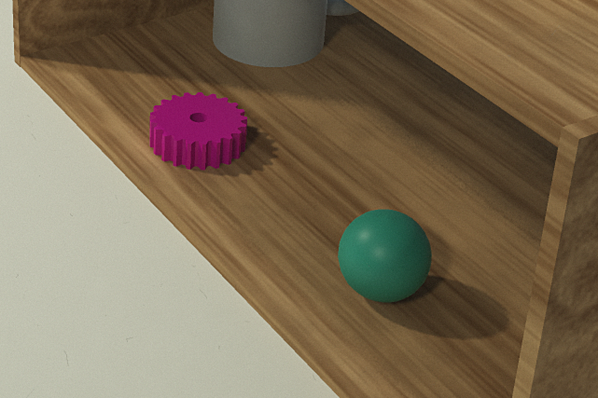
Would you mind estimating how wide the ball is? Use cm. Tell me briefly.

About 4.1 cm.

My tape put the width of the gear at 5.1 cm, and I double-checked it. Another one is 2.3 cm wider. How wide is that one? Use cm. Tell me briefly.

That would be 7.4 cm.

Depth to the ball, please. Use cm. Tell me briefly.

That's 66.3 cm.

